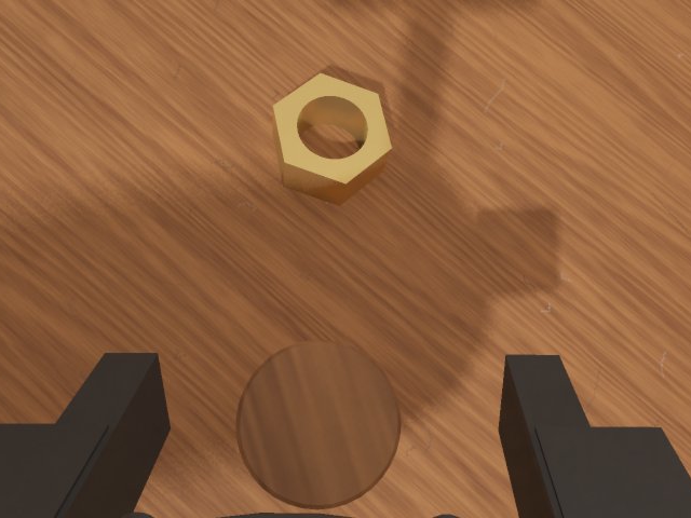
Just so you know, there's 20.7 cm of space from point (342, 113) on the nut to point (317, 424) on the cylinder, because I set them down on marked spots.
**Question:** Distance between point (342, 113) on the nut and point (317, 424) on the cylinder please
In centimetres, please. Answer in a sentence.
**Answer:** From point (342, 113) on the nut to point (317, 424) on the cylinder it is 20.7 cm.

